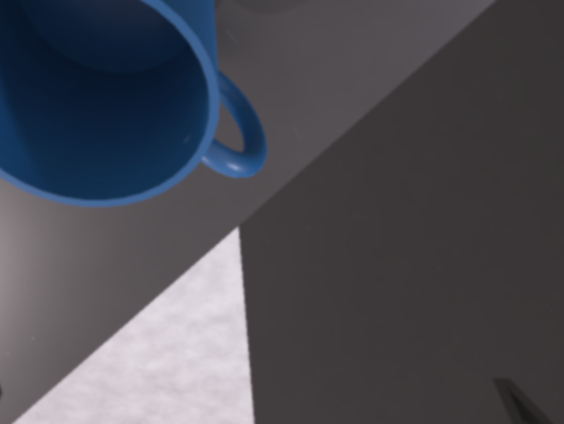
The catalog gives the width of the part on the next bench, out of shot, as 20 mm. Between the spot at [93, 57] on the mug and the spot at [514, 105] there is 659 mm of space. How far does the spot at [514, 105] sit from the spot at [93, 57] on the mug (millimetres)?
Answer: 659
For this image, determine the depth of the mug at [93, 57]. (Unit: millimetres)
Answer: 321
